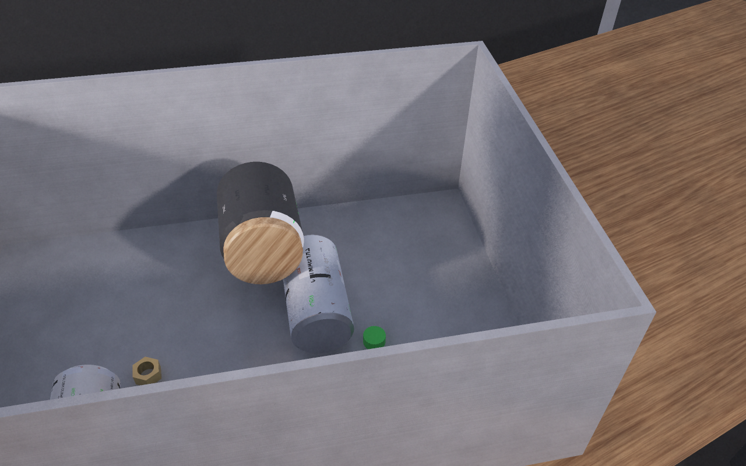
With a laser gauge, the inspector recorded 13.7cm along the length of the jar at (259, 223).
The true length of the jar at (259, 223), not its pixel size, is 13.7cm.
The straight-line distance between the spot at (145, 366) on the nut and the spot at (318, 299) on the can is 19.5cm.
